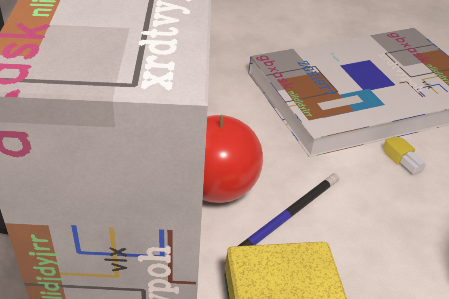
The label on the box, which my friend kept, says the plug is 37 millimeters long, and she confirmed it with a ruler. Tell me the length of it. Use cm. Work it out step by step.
Physical size = 3.7 cm, as given
Answer: 3.7 cm
